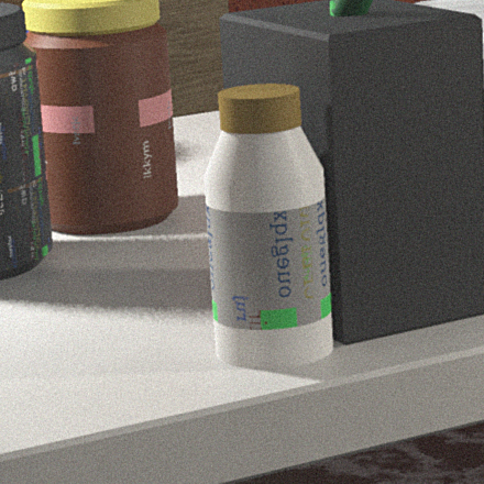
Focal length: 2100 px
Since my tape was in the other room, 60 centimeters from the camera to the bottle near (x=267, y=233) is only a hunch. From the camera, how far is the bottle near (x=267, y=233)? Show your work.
Actual size: about 10.4 cm
Edges: (259, 85), (274, 367)
Apparent size = sqrt((274 - 259)^2 + (367 - 85)^2) = 282 px
Depth = focal length * actual size / apparent size = 2100 * 10.4 / 282 = 77.4 cm
